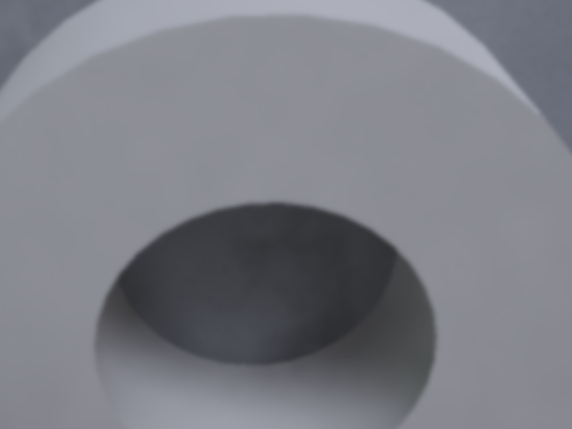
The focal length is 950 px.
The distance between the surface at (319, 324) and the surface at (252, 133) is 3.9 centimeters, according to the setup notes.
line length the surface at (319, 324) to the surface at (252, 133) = 3.9 centimeters
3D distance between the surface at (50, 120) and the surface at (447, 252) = 3.7 centimeters
